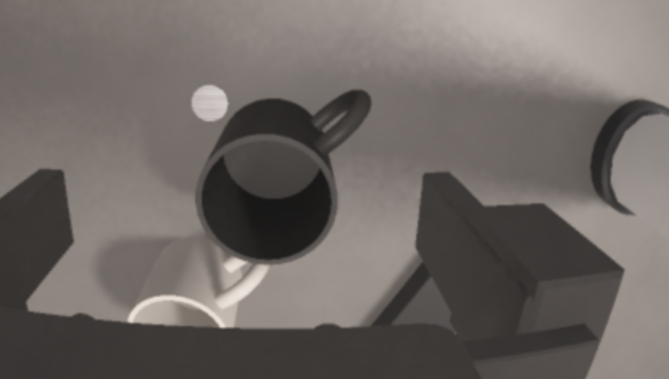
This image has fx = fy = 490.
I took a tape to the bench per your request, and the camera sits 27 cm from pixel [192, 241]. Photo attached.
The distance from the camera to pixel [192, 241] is 27 cm.
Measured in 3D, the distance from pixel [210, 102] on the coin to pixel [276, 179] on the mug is 5.5 cm.
